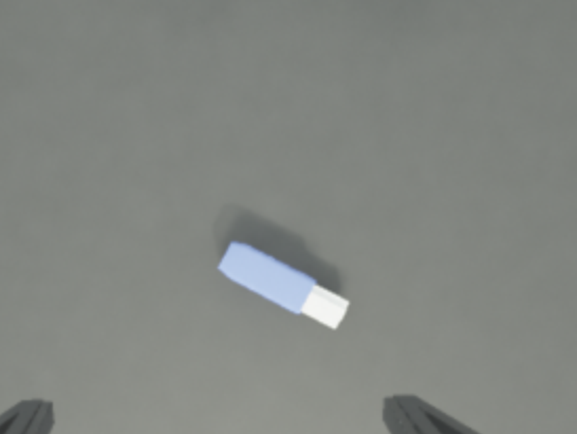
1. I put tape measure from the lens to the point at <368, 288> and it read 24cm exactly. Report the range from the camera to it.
Based on your figure, 24cm.
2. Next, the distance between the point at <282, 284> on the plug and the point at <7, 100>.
Straight line: 17.4cm.
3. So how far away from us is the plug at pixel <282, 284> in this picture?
Depth: 22.3cm.
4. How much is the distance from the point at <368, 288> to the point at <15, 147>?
I get 19.3cm.
